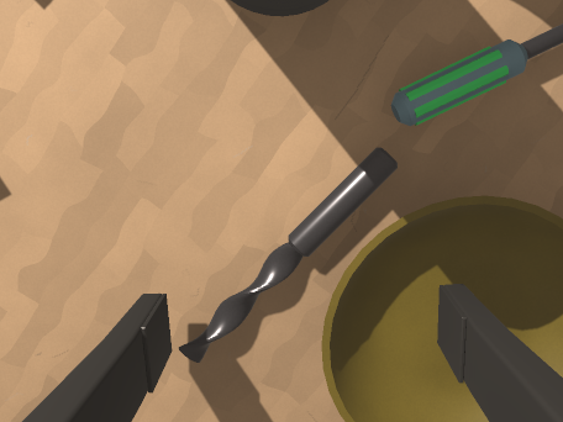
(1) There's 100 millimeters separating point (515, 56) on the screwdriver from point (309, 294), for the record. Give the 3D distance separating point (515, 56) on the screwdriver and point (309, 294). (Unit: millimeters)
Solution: 100 millimeters
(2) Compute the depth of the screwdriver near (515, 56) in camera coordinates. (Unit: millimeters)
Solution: 129 millimeters
